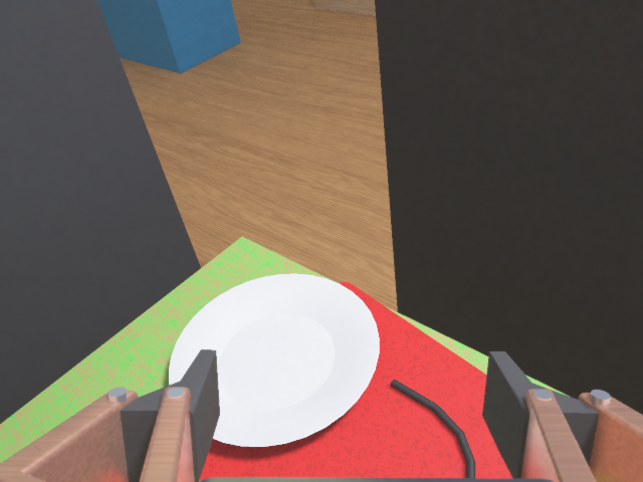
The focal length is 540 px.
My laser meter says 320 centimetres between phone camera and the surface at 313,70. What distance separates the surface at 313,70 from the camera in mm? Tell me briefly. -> The camera is 3200 mm from the surface at 313,70.
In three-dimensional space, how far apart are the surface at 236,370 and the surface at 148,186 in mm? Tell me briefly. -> 390 mm
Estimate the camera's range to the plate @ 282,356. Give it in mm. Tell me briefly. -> 598 mm from the camera.
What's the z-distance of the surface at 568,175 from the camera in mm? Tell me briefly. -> The camera is 809 mm from the surface at 568,175.
